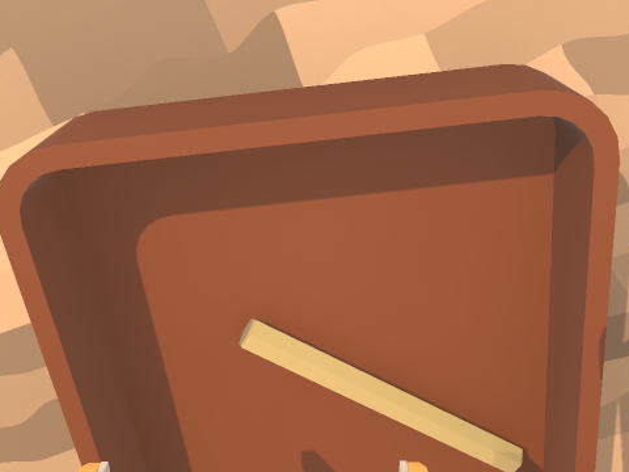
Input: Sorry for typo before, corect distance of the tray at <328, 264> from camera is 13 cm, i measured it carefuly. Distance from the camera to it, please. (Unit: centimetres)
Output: 13 cm
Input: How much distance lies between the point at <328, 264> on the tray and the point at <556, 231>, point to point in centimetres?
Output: 4.4 cm
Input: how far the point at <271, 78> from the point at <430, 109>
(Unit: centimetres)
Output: 3.3 cm
